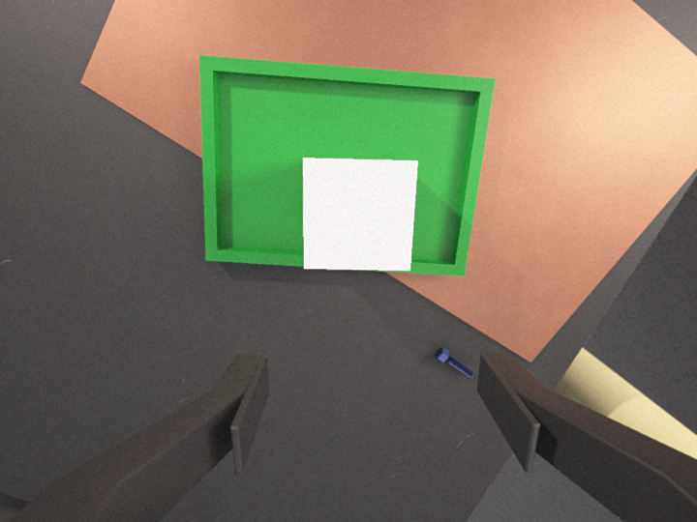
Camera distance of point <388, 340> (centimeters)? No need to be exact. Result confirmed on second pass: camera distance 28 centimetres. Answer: 28 centimetres.
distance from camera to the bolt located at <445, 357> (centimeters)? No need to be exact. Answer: Approximately 27 centimetres.
